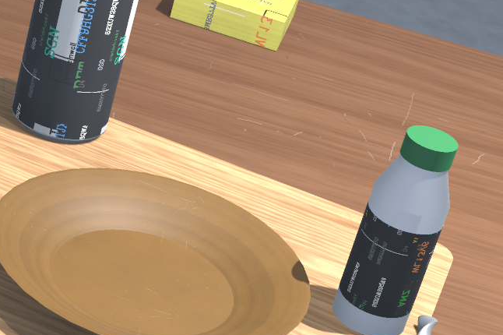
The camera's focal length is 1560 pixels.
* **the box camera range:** 126 centimetres.
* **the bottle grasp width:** 4.4 centimetres.
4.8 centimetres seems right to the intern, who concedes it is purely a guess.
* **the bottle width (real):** 4.4 centimetres.
